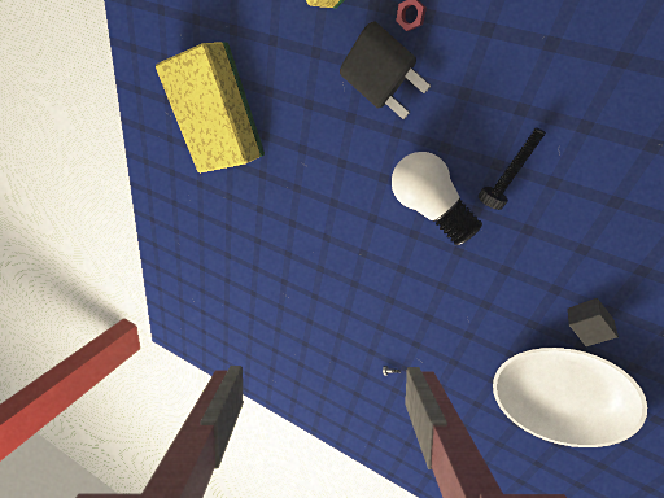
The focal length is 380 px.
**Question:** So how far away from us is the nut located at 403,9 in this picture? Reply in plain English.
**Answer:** 24.5 cm from the camera.

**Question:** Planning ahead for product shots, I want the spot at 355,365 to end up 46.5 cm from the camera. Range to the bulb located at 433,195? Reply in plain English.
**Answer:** 26.1 cm from the camera.

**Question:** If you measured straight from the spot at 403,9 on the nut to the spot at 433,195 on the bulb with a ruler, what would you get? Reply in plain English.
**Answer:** roughly 12.1 cm

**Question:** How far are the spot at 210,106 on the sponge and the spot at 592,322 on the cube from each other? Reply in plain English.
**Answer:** ~33.5 cm

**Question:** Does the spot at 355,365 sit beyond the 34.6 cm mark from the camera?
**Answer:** Yes.

